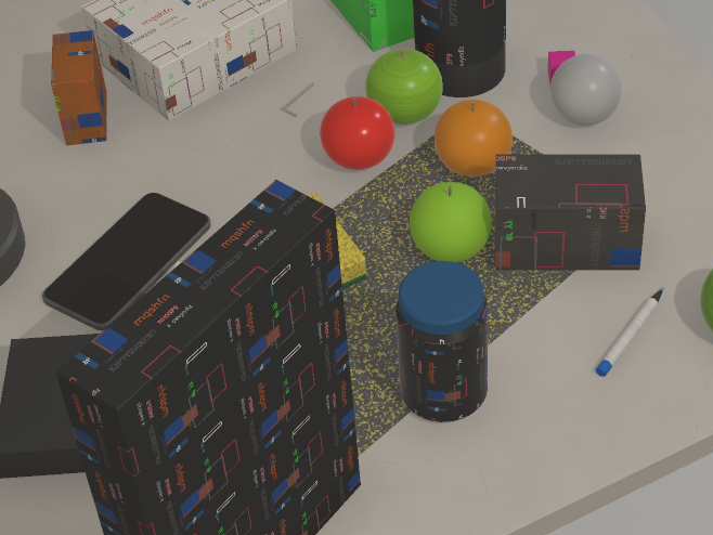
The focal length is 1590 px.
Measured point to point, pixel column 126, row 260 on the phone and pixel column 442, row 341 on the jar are 34 centimeters apart.
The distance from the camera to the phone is 136 centimeters.
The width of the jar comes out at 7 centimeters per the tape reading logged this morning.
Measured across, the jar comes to 7 centimeters.
